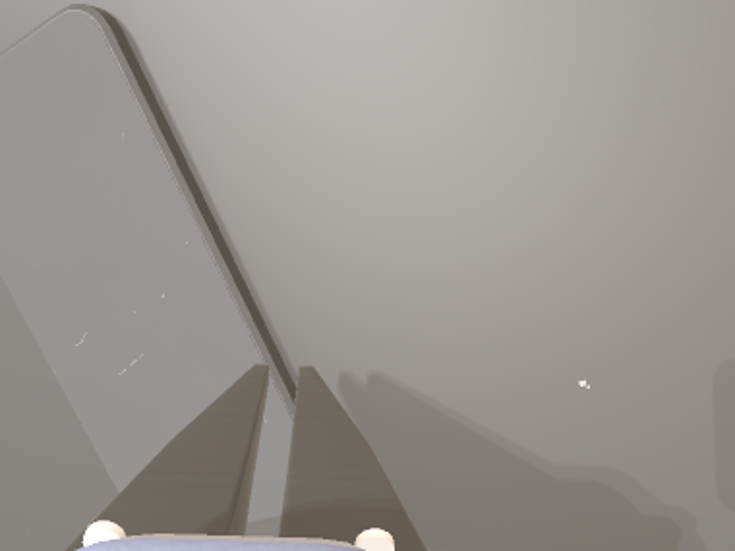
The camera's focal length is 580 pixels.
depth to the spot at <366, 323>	0.163 metres.
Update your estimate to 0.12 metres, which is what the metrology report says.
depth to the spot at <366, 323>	0.12 metres.
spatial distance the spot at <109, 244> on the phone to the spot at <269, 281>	0.036 metres.
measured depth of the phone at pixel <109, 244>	0.122 metres.
